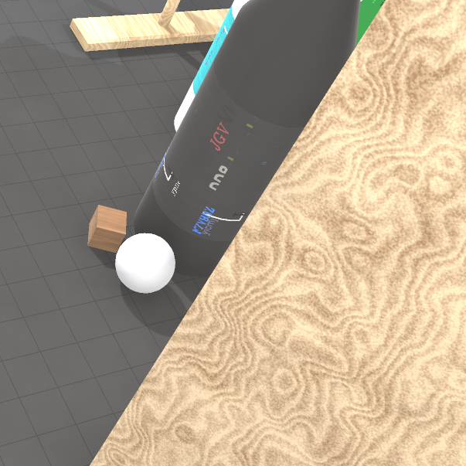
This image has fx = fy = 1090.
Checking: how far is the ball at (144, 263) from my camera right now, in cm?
70 cm

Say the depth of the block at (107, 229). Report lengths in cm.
73 cm

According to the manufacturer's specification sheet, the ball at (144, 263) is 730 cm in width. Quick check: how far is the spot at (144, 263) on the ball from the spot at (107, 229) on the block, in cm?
4 cm

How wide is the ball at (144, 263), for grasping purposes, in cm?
Roughly 4 cm. The 730 cm figure must have the wrong number or unit.

